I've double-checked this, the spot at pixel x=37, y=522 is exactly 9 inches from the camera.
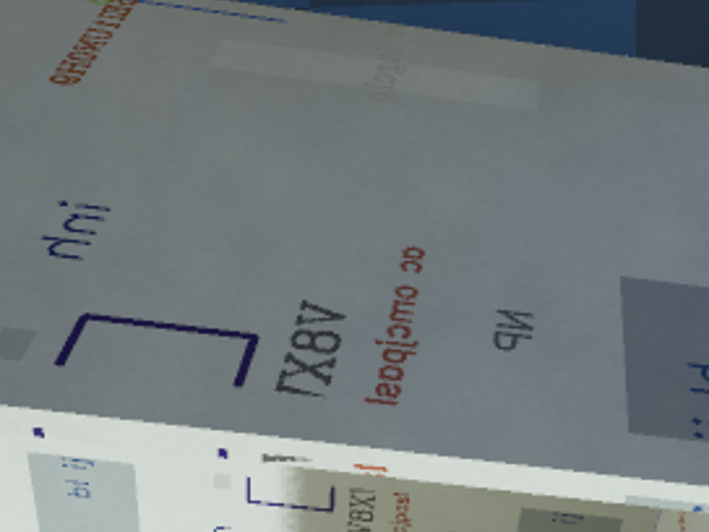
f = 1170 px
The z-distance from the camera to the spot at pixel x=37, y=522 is 9 inches.
